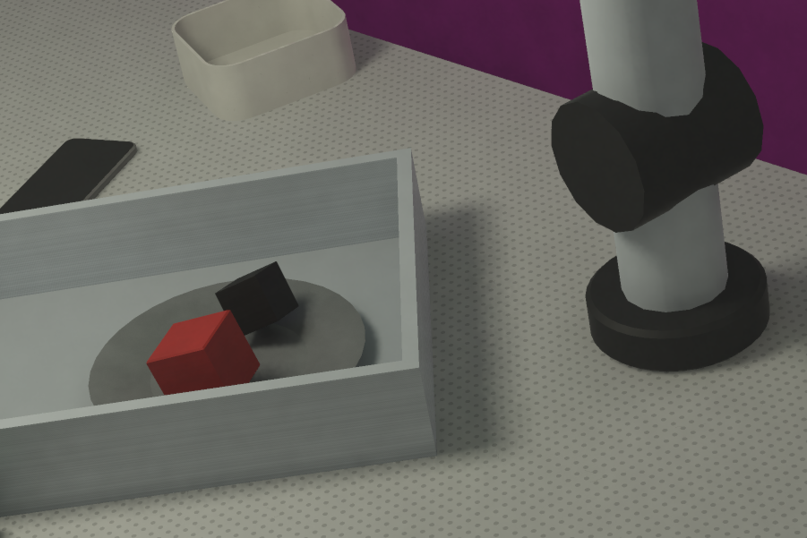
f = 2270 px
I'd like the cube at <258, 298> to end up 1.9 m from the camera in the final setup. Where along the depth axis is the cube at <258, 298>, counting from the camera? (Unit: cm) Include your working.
Actual span ≈ 4.7 cm
Endpoints: (232, 312), (287, 284)
Span in the image = √((287 − 232)² + (312 − 284)²) = 62 px
Distance from the camera = focal length × actual span ÷ span in the image = 2270 × 4.7 ÷ 62 = 172.1 cm
